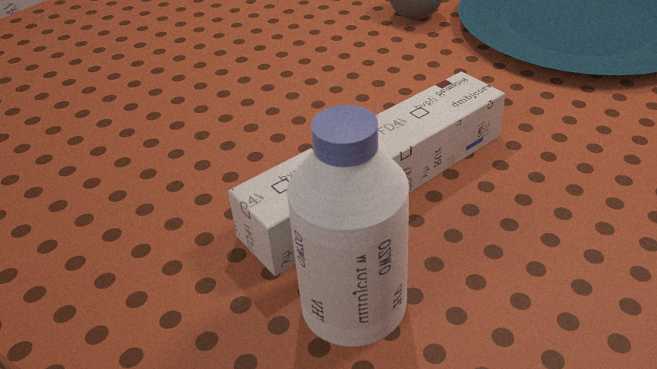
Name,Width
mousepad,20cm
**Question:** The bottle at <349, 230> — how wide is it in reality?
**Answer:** It's about 6cm across.

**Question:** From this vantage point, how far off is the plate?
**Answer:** I'd estimate 62cm.

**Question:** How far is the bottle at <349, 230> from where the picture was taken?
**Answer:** Around 27cm.

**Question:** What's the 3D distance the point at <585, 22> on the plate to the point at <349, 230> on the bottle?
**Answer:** approx 44cm

